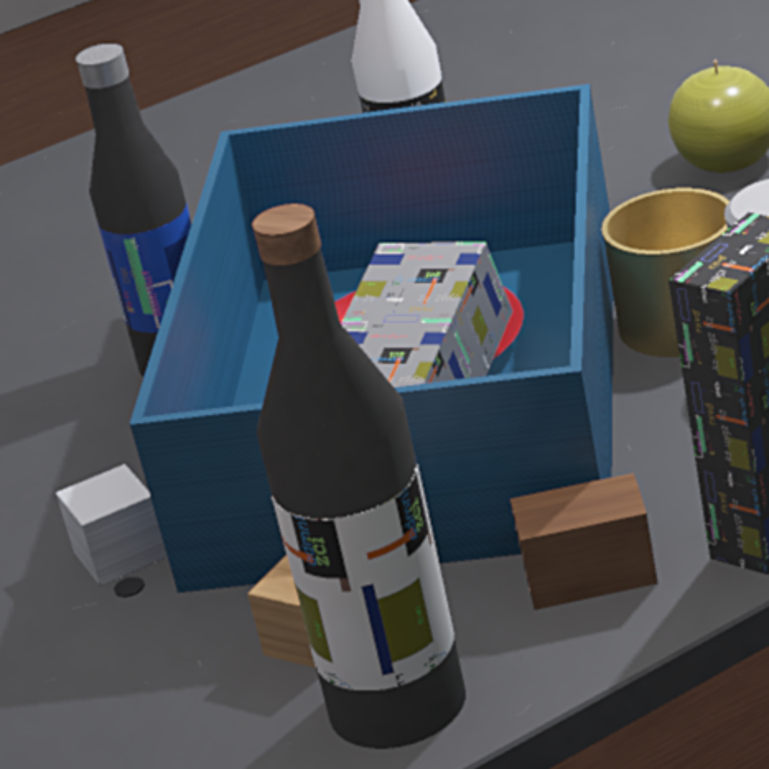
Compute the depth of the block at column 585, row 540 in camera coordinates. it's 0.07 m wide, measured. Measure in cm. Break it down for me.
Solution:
Real size = 7.0 cm (from the question)
Endpoints: (523, 554), (648, 527)
Size in pixels = √((648 − 523)² + (554 − 527)²) = 128 px
Focal length ≈ 2530 px
Distance from the camera = focal length × real size / size in pixels = 2530 × 7.0 / 128 = 138.4 cm
